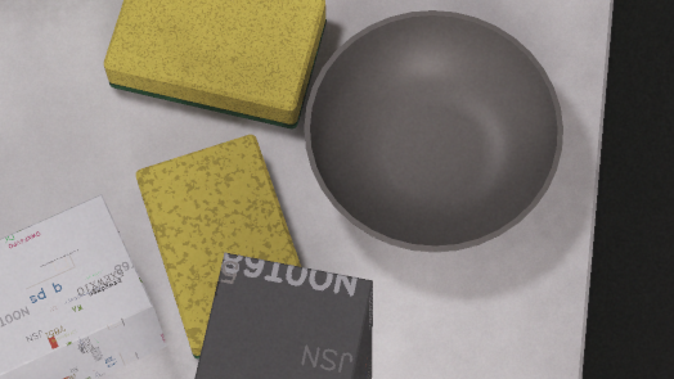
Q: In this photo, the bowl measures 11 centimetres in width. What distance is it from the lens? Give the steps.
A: Real size ~ 11.0 cm (as stated)
Endpoints: (320, 187), (546, 74)
Size in the image = sqrt((546 - 320)**2 + (187 - 74)**2) = 253 px
Focal length ~ 2000 px
Distance = focal length * real size / size in the image = 2000 * 11.0 / 253 = 87.0 cm
